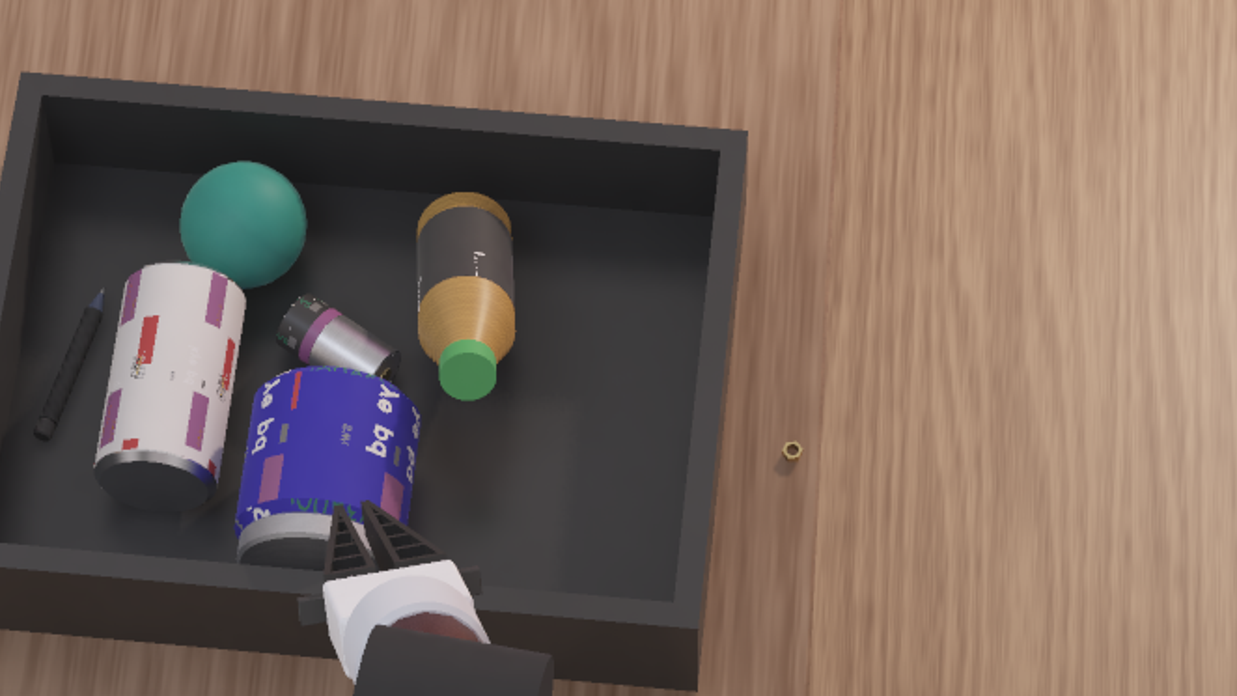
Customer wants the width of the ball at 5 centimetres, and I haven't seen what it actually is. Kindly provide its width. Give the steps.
Distance ≈ 288.8 cm
Opposite edges: (189, 192), (299, 251)
Span in the image = √((299 - 189)² + (251 - 192)²) = 125 px
Focal length ≈ 5330 px
Physical span = distance × span in the image / focal length = 288.8 × 125 / 5330 = 6.8 cm
